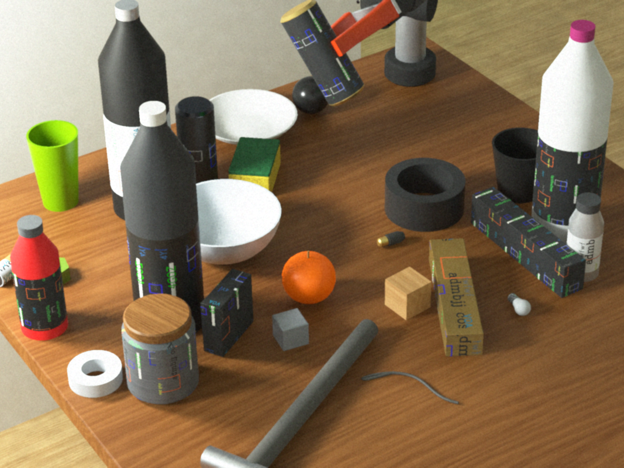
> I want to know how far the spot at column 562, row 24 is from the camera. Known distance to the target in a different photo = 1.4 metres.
Close to 3.92 metres.
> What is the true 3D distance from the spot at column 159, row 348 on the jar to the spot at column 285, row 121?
roughly 0.63 metres
